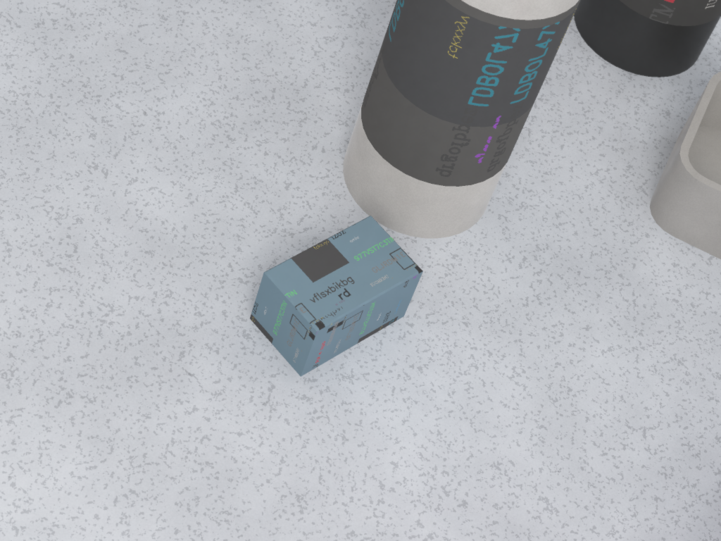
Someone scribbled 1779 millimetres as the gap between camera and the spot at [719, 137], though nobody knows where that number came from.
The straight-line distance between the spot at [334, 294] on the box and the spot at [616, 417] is 148 millimetres.
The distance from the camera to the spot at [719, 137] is 919 millimetres.
